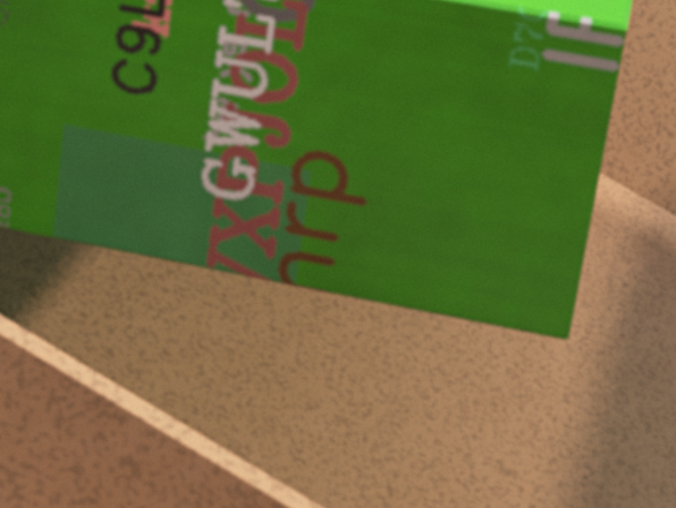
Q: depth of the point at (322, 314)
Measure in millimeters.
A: 581
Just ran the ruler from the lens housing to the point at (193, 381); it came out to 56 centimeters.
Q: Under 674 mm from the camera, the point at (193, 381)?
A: Yep
